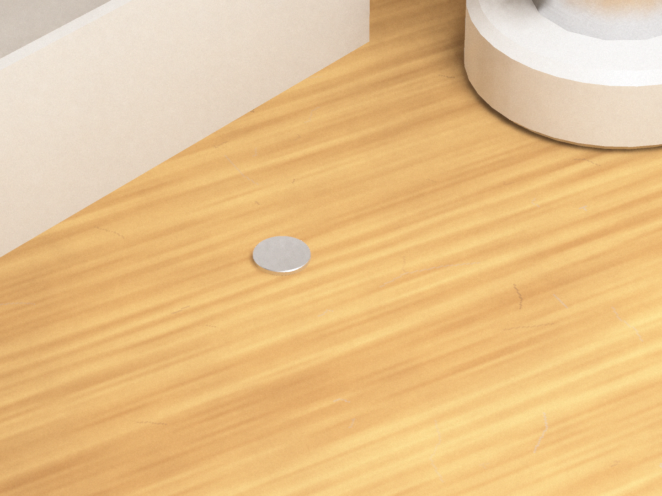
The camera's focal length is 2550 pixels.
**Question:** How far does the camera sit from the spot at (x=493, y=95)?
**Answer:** ~95.6 centimetres

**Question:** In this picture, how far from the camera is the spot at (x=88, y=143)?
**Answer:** ~90.3 centimetres

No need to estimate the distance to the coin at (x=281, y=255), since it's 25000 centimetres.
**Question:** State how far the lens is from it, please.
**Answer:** I think there's been a mix-up: it looks like 89.2 centimetres, not 25000 centimetres.

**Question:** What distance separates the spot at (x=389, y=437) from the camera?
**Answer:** ~82 centimetres

